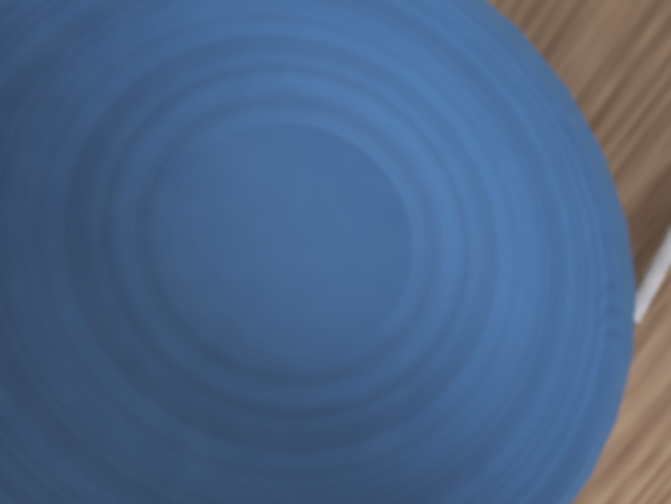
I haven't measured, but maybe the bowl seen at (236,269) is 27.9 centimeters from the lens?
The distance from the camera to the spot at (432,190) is 23.3 centimeters.
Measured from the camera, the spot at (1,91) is 20.9 centimeters away.
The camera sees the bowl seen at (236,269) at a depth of 25.4 centimeters.
